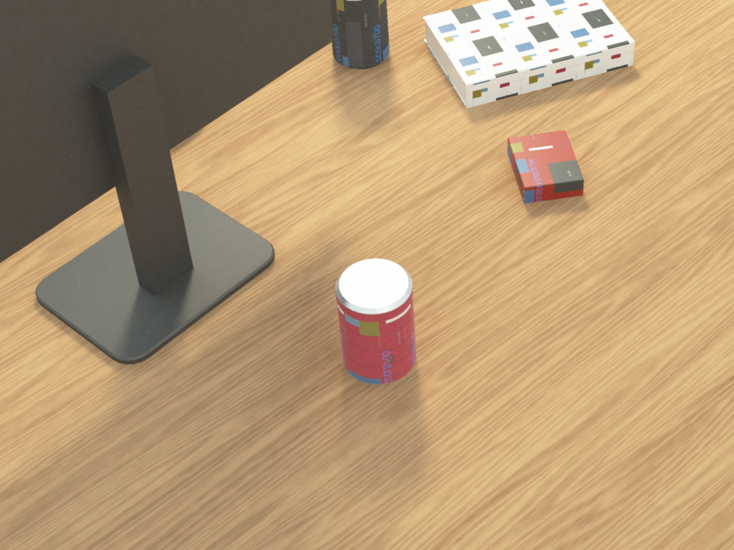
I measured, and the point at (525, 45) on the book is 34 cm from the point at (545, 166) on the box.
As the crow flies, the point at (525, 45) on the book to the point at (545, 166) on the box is 34 cm.
